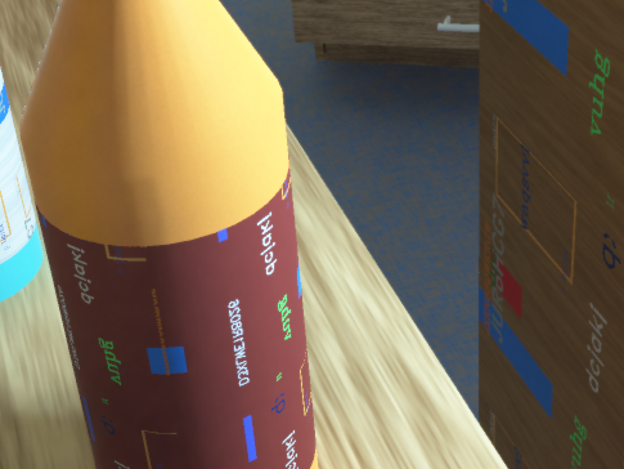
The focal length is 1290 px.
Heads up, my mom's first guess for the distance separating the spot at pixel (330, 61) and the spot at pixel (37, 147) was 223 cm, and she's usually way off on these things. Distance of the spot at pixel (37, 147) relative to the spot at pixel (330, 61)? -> Around 188.9 cm.
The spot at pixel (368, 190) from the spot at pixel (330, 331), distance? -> Close to 139.9 cm.
